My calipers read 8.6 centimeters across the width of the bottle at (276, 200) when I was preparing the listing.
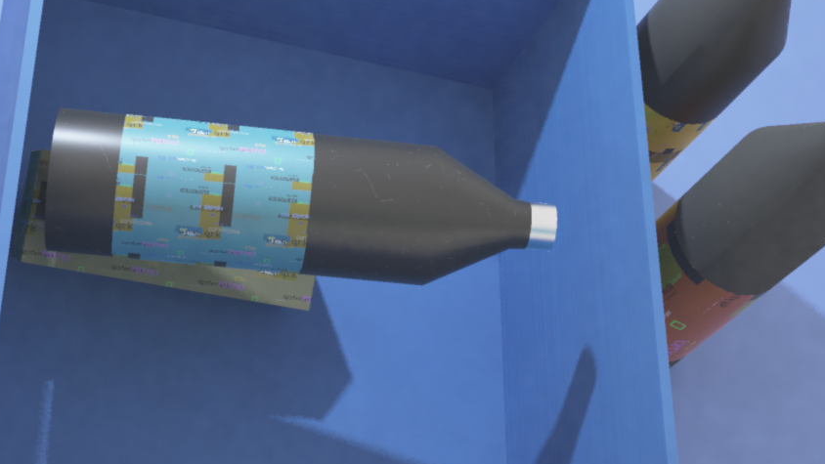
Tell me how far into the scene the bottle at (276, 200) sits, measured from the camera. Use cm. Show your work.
Real size = 8.6 cm (given)
Edges: (295, 273), (308, 133)
Size in pixels = √((308 - 295)² + (273 - 133)²) = 141 px
Focal length ≈ 1610 px
Depth = focal length × real size / size in pixels = 1610 × 8.6 / 141 = 98.2 cm
